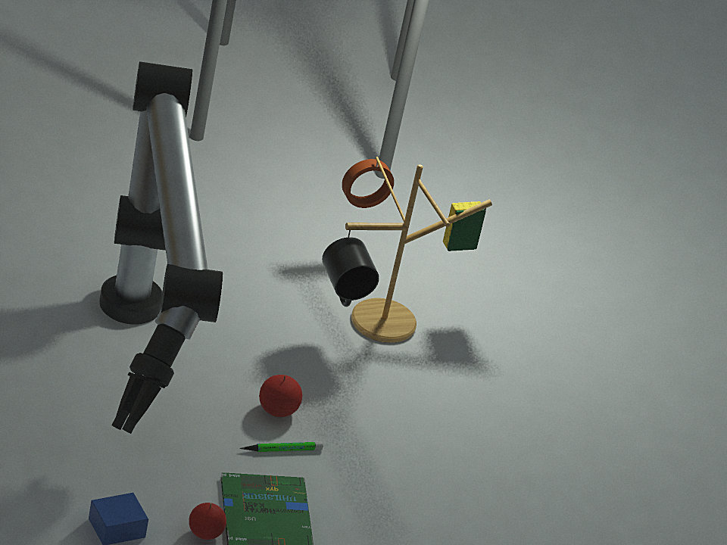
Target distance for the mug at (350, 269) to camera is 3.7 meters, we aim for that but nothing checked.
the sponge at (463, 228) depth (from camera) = 4.6 meters.
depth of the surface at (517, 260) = 4.9 meters.
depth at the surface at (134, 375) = 4.2 meters.
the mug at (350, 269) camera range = 4.5 meters.
